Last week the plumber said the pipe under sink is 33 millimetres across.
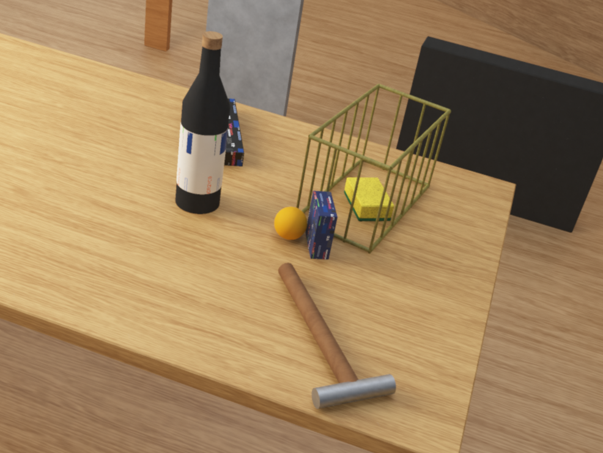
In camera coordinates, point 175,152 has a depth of 1500 millimetres.
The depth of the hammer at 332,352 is 1077 millimetres.
